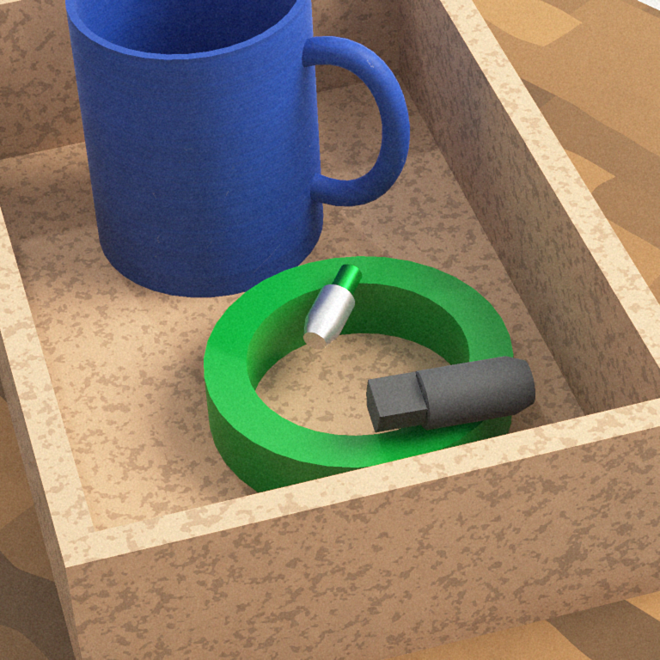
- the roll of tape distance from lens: 80.6 cm.
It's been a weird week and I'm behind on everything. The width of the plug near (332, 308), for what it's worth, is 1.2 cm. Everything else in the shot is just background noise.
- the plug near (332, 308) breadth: 1.2 cm.
